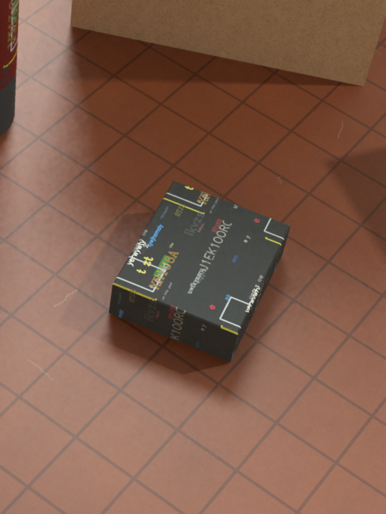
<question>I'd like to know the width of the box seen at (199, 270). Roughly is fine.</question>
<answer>8 centimeters</answer>
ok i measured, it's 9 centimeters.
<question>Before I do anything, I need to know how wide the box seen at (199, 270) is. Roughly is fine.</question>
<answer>9 centimeters</answer>
